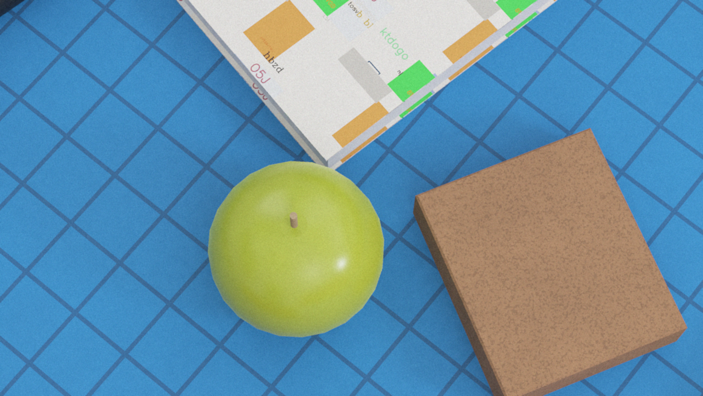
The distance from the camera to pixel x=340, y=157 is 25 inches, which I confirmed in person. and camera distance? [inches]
I'll go with the given 25 inches.
